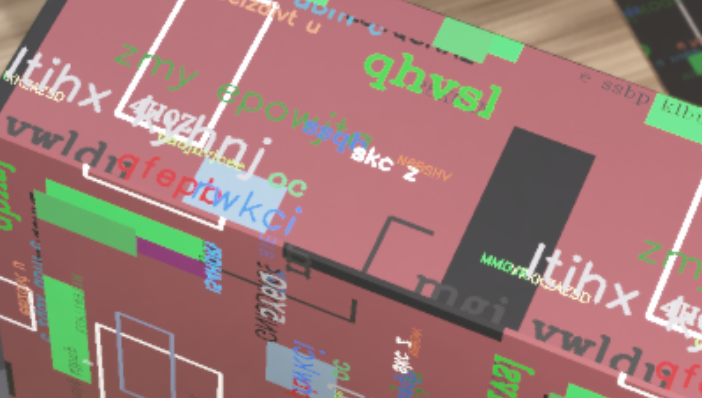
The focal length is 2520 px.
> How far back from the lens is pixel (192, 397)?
Approximately 0.502 m
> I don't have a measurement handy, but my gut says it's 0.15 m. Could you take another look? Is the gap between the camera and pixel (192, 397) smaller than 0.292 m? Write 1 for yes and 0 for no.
0
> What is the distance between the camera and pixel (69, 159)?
Approximately 0.447 m
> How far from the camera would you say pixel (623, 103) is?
Approximately 0.458 m
